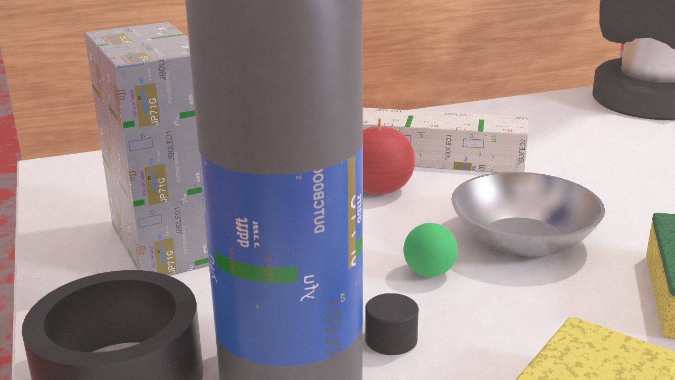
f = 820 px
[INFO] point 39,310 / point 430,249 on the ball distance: 10.4 inches
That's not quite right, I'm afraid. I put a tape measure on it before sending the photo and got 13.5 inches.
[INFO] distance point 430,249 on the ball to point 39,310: 13.5 inches
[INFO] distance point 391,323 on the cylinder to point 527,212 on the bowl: 11.5 inches
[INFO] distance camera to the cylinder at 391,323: 26.2 inches
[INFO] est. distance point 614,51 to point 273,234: 51 inches
